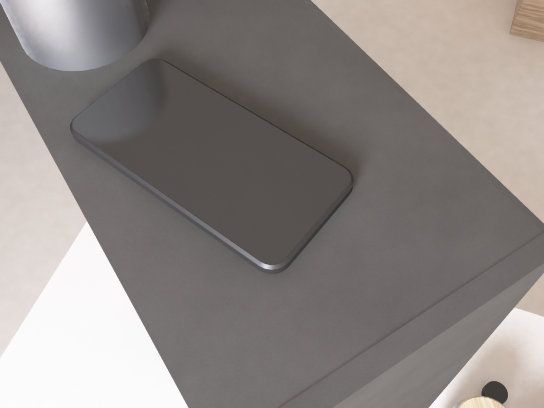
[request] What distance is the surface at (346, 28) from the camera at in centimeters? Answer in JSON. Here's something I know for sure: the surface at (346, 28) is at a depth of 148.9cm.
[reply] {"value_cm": 148.9}
